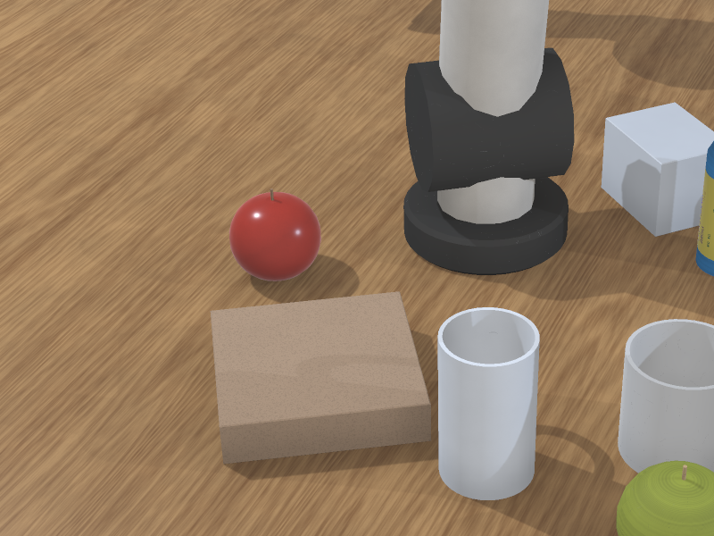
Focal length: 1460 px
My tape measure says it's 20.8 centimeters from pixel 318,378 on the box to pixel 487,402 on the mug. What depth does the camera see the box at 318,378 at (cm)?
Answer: Approx. 139.7 centimeters
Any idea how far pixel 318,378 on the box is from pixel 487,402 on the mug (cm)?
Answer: 20.8 centimeters
